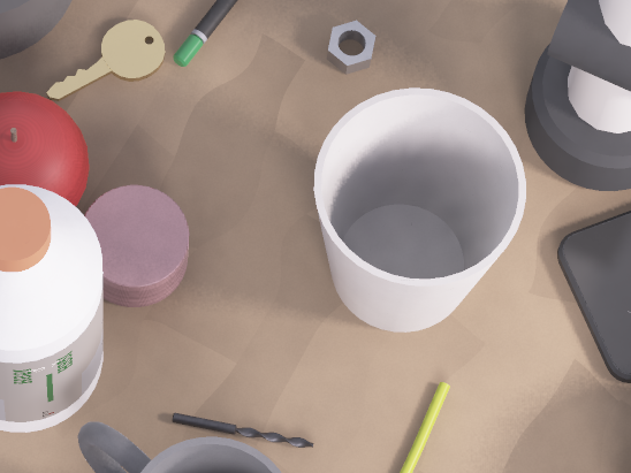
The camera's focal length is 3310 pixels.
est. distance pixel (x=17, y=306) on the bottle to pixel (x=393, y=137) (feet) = 0.6
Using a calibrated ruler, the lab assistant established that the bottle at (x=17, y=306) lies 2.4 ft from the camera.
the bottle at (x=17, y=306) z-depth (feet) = 2.4
